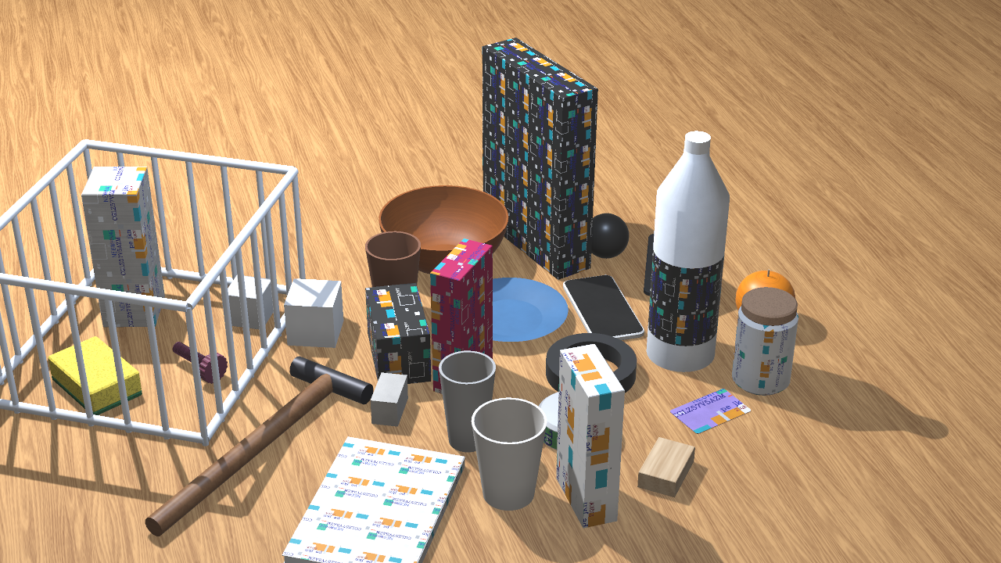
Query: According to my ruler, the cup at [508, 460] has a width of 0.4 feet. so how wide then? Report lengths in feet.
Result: 0.4
